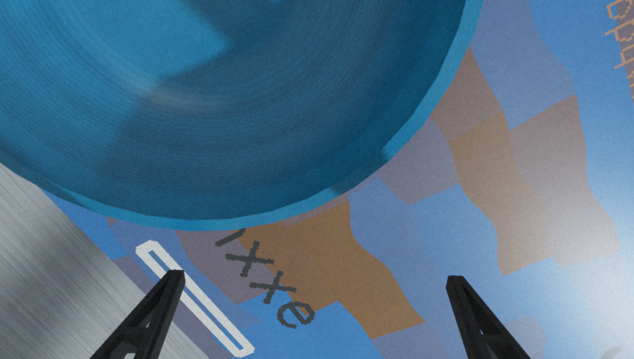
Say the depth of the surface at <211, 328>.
That's 16.1 centimetres.

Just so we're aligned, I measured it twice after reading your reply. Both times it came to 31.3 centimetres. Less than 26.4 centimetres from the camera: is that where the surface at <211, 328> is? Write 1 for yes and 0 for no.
0

